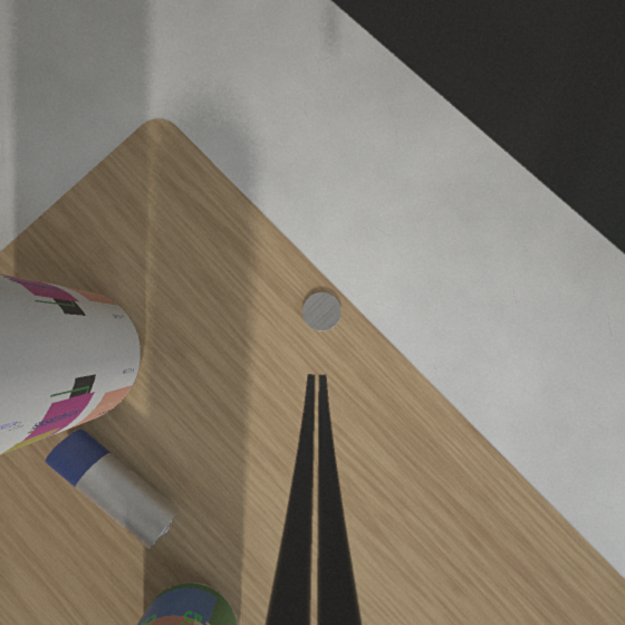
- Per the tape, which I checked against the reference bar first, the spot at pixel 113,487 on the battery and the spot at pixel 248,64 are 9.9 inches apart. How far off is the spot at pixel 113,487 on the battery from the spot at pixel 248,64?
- 9.9 inches
